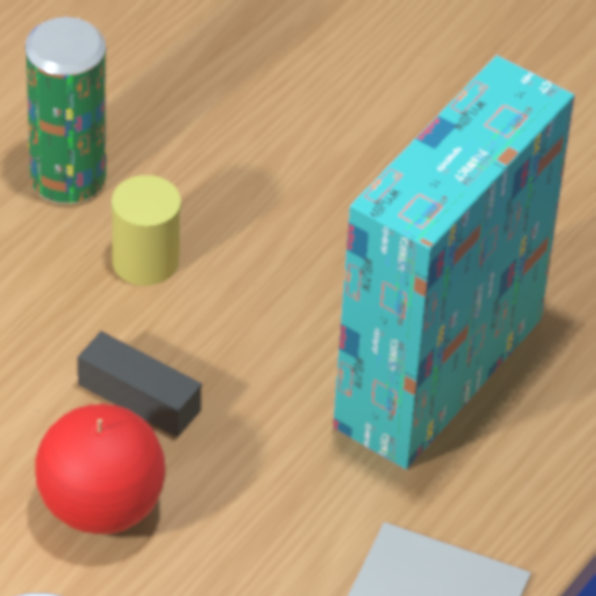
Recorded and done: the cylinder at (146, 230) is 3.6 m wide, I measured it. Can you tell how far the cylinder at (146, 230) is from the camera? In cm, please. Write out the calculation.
3.6 m can't be right, so I'll go by the picture.
Actual span ≈ 4.4 cm
Opposite edges: (112, 229), (178, 229)
Apparent span = 178 − 112 = 66 px
Focal length ≈ 3290 px
Distance = focal length × actual span ÷ apparent span = 3290 × 4.4 ÷ 66 = 219.3 cm
